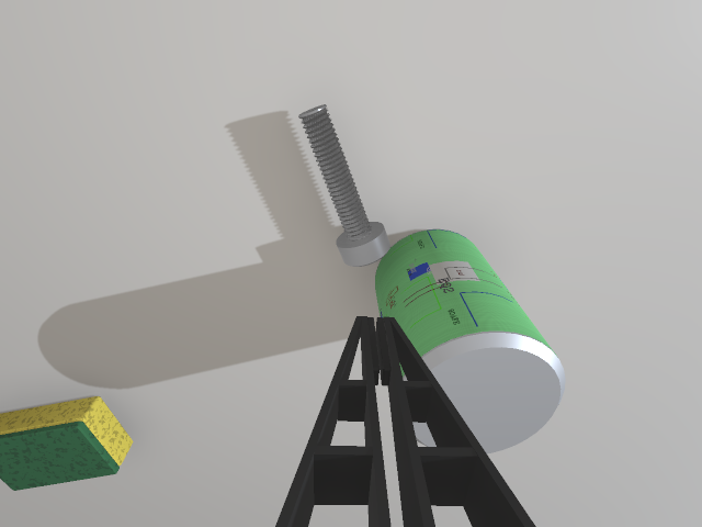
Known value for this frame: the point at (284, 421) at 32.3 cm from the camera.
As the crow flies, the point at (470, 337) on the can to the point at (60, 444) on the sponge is 31.4 cm.
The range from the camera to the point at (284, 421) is 32.3 cm.
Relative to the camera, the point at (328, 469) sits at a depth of 6.3 cm.
